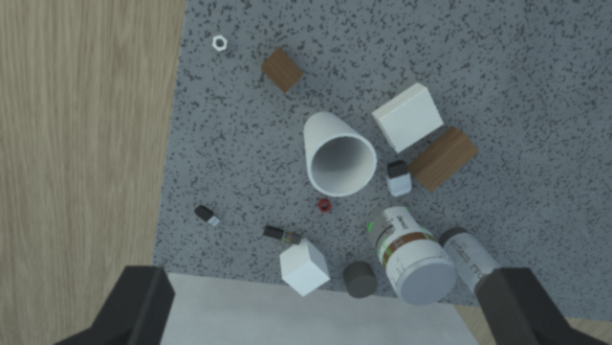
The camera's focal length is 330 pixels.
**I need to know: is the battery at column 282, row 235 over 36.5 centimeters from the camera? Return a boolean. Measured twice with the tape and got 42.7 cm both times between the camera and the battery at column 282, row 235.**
true

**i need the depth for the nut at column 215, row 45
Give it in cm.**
about 31.7 centimeters

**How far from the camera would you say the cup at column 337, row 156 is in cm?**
about 36.5 centimeters

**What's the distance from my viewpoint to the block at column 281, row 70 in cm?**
about 31.7 centimeters

